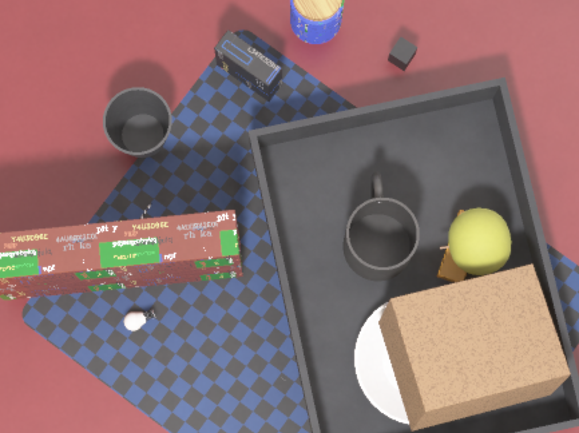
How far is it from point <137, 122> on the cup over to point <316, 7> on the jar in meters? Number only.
0.26
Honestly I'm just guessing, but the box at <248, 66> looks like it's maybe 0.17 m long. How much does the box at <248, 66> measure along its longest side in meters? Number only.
0.09
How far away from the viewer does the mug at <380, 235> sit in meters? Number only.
2.03
